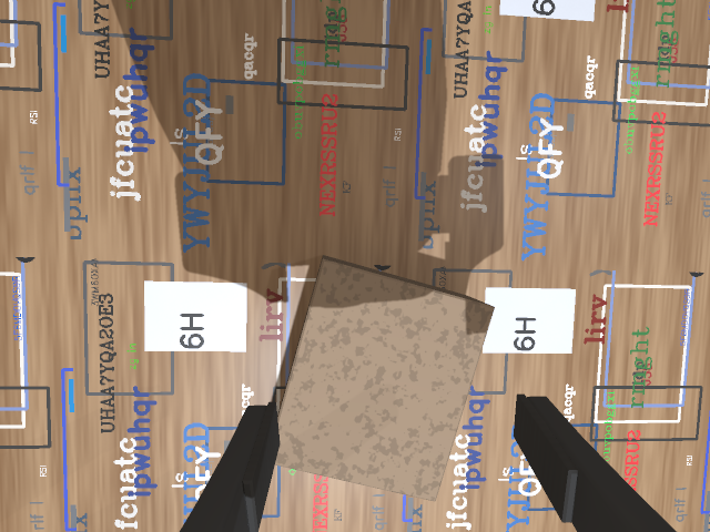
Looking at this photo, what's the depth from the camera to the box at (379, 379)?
0.163 m
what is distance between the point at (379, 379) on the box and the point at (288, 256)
0.069 m
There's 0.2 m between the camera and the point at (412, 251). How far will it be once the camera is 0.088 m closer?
0.112 m
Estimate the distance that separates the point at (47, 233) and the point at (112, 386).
0.076 m
